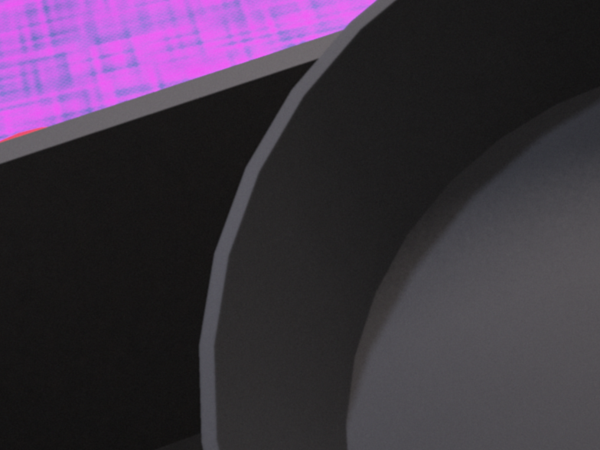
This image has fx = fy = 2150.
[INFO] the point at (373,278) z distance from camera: 480 millimeters.
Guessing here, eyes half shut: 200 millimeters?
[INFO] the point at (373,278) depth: 480 millimeters.
